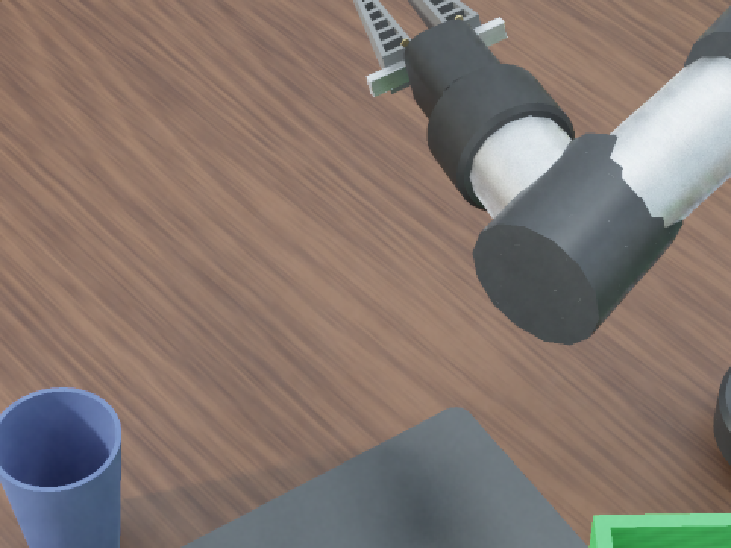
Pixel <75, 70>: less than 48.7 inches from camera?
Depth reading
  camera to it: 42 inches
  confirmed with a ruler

Yes

